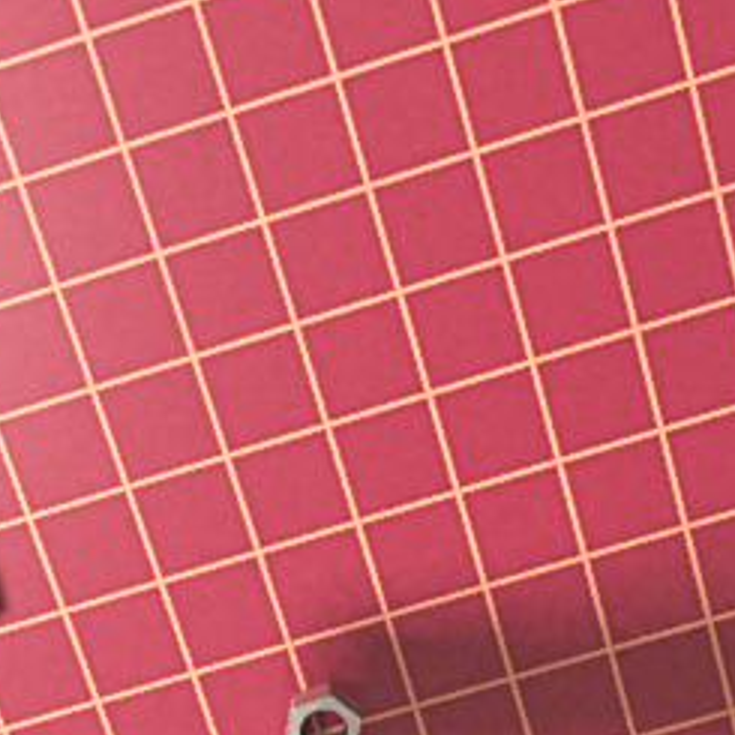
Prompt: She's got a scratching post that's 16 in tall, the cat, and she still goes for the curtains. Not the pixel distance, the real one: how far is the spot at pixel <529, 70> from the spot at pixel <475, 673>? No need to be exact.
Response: Approximately 3 in

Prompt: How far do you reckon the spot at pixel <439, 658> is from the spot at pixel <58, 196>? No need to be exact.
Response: Approximately 3 in

